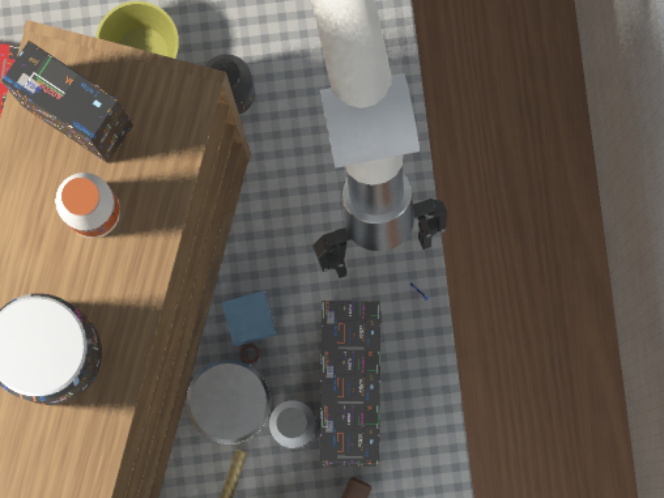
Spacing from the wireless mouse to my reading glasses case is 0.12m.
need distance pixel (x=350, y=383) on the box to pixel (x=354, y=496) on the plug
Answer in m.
0.22m
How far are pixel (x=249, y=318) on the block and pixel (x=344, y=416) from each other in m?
0.23m
